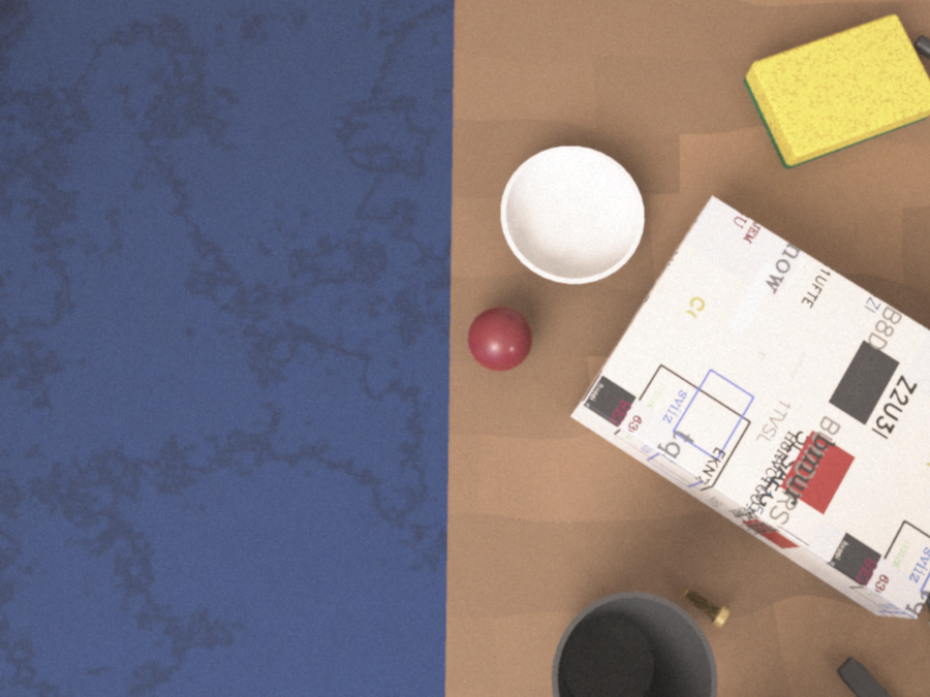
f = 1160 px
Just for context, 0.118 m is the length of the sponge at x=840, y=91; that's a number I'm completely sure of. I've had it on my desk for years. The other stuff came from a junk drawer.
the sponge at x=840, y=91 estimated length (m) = 0.118
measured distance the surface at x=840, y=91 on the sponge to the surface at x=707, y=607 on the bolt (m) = 0.356
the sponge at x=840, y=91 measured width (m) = 0.077
